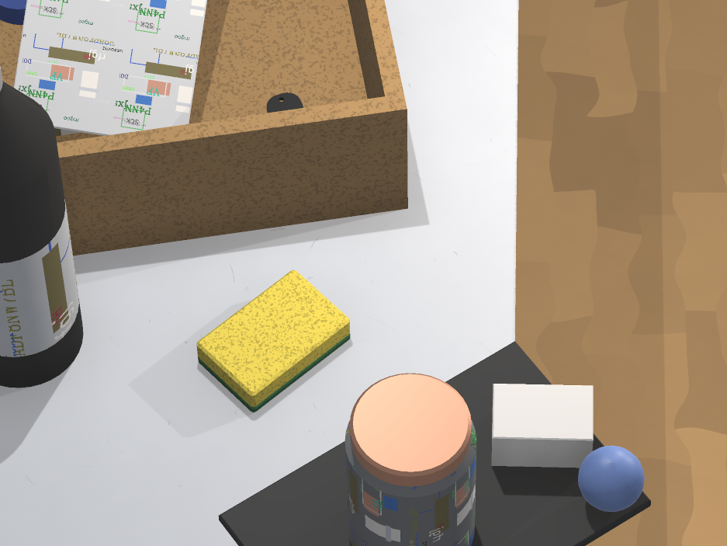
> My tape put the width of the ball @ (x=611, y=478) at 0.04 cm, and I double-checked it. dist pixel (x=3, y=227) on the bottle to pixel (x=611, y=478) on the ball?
0.47 m
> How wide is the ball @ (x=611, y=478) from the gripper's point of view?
0.04 cm can't be right. It looks like about 0.04 m.
